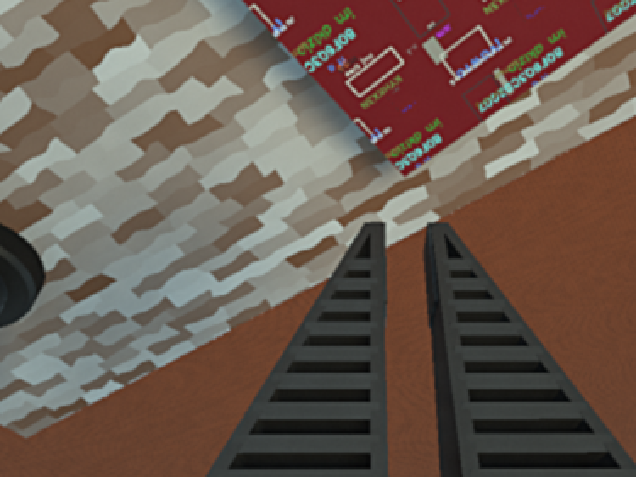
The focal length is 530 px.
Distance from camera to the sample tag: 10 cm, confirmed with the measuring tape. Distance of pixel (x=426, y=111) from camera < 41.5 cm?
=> yep
